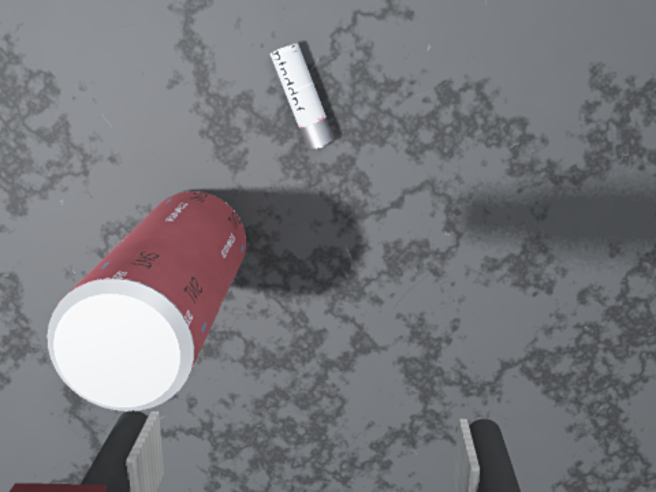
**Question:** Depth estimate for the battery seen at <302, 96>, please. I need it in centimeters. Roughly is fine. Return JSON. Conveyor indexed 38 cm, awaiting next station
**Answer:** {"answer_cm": 34}

